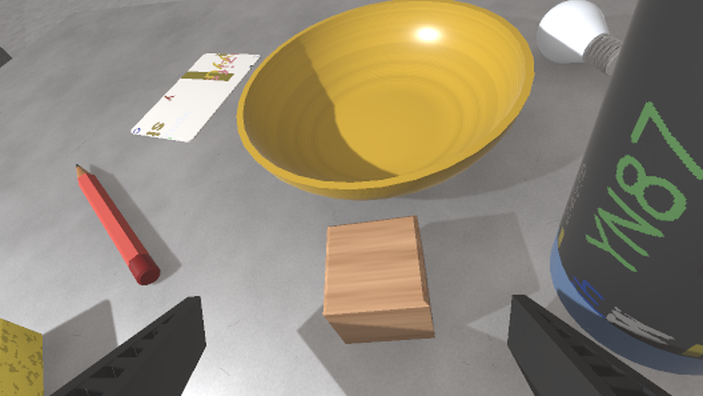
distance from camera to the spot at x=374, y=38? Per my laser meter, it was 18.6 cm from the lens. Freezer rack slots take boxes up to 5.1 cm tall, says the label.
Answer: 18.6 cm
